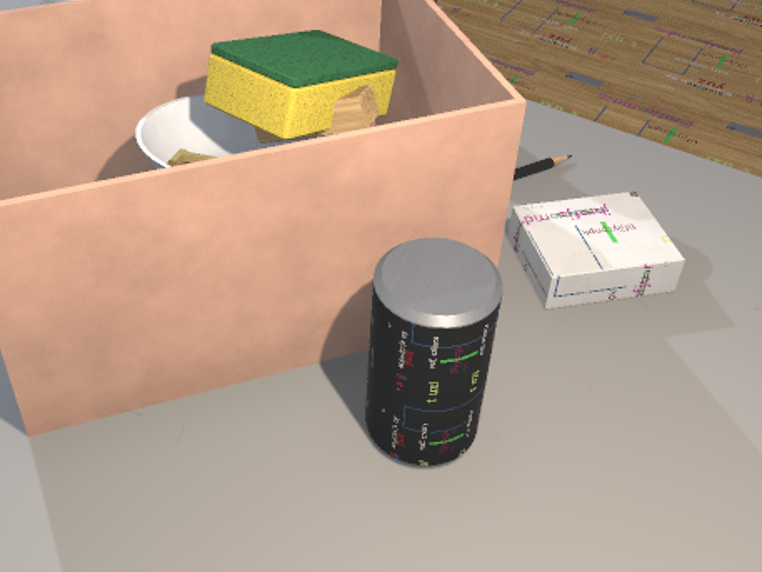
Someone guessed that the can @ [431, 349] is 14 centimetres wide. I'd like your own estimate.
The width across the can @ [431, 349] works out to 6 centimetres.
